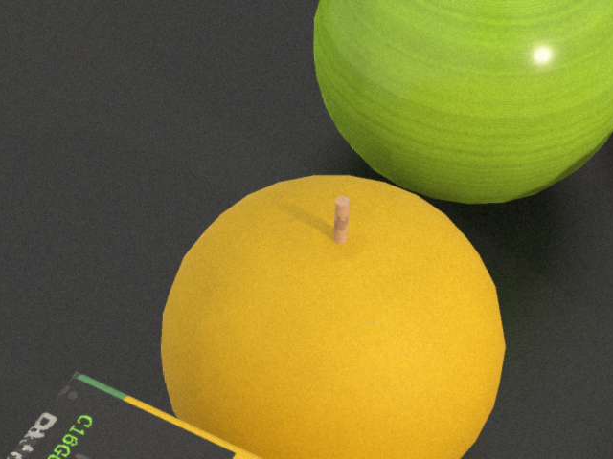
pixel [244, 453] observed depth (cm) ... 18.9
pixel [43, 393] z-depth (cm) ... 28
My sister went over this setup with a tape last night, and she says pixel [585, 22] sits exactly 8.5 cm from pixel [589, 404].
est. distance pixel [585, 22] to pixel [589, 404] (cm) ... 8.5
